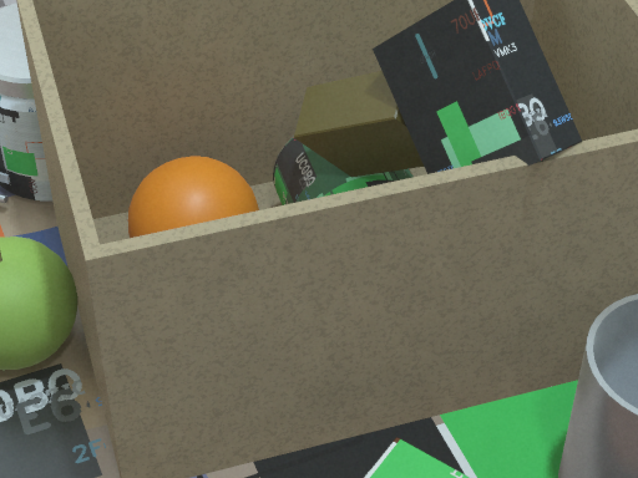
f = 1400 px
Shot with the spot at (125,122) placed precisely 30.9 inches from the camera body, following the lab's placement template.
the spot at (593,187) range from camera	25.3 inches
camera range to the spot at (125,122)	30.9 inches
